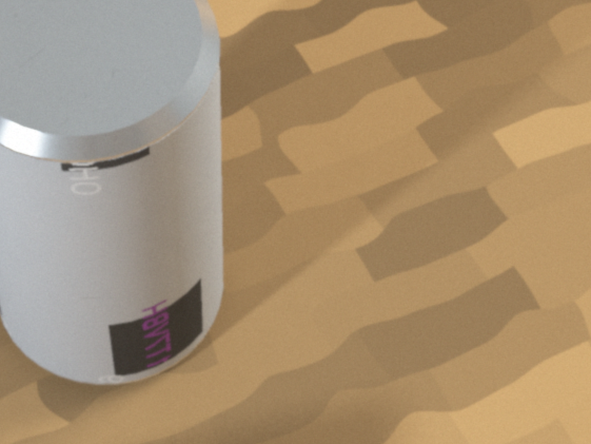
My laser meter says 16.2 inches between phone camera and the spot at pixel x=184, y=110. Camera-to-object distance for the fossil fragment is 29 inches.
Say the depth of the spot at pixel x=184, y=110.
16.2 inches
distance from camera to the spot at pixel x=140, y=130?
about 16 inches
